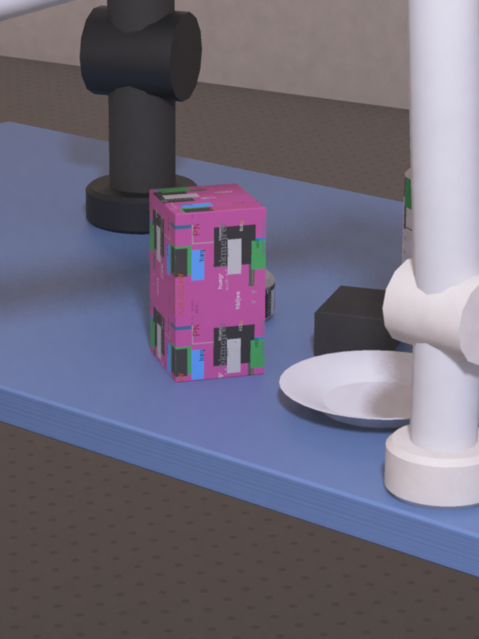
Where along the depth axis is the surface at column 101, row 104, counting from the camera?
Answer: ~5.48 meters
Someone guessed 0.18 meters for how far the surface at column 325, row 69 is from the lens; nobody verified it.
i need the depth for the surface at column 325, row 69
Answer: ~5.55 meters
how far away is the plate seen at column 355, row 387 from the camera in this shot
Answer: ~1.54 meters
